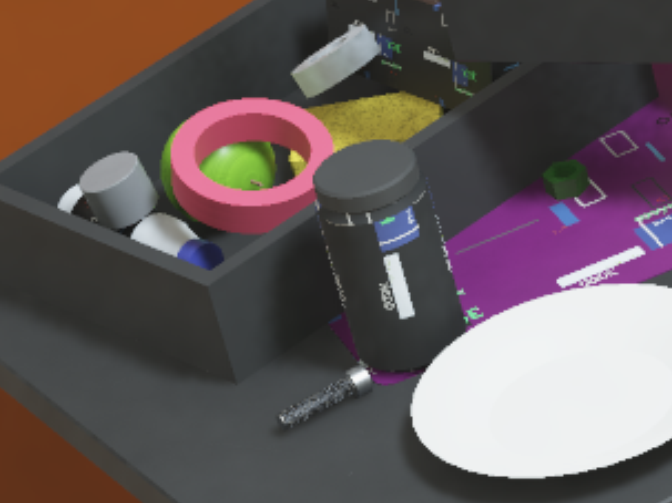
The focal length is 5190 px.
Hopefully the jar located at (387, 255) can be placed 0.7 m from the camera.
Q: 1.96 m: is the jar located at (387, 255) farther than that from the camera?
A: Yes.
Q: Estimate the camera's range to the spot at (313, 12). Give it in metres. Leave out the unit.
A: 3.57
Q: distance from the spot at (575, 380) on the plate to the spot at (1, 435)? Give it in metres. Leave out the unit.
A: 0.79
